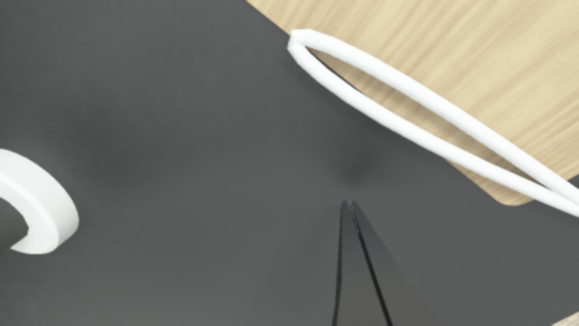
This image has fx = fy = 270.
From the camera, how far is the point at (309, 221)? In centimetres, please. 17.5 cm
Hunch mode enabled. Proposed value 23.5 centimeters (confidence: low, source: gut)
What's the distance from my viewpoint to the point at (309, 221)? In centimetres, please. 17.5 cm
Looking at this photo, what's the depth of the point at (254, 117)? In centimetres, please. 14.5 cm
